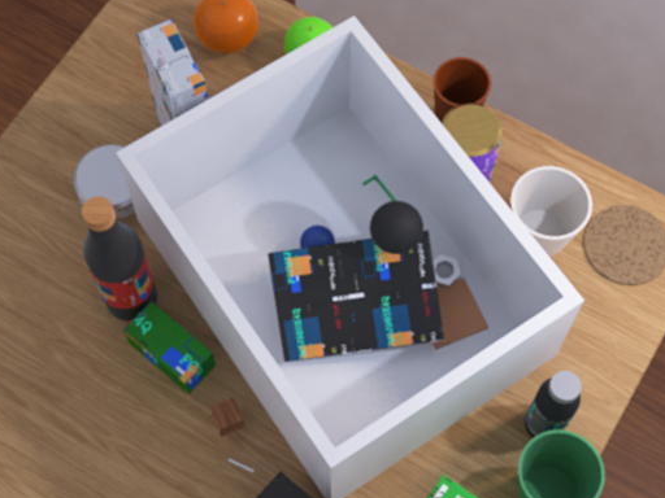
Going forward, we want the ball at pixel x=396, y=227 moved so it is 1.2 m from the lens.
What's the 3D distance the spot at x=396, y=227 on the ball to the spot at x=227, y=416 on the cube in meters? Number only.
0.27
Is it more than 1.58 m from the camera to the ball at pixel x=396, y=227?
no
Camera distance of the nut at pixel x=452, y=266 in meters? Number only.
1.45
